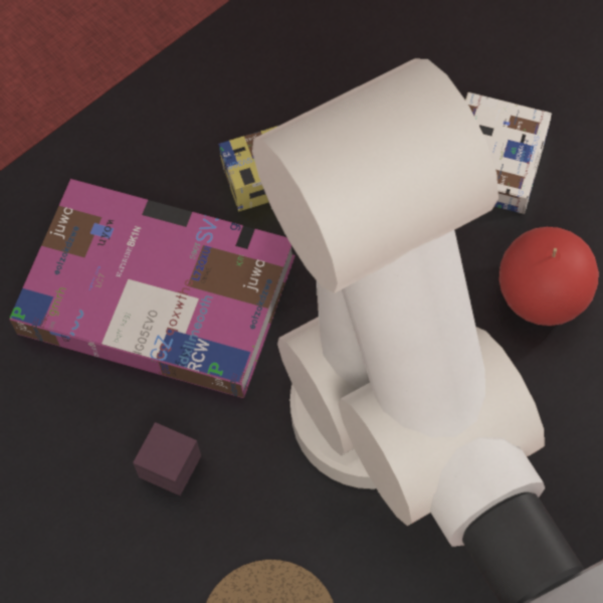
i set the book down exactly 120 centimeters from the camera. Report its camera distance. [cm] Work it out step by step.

Depth: about 120.0 cm (given)
So the depth is 120.0 cm.
